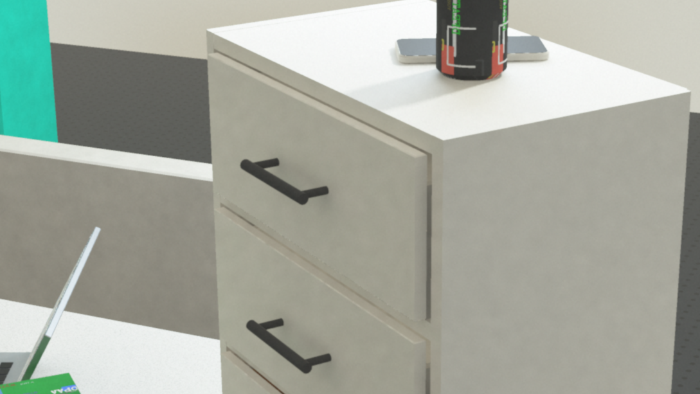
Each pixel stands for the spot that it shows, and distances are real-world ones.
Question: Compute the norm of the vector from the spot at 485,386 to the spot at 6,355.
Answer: 0.92 metres

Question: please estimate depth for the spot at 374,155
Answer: 1.37 metres

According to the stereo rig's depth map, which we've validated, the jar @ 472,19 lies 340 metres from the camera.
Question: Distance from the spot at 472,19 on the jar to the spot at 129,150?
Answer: 4.31 metres

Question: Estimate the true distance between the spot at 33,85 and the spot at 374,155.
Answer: 3.17 metres

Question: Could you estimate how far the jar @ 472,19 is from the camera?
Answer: 340 metres can't be right. It looks like about 1.43 metres.

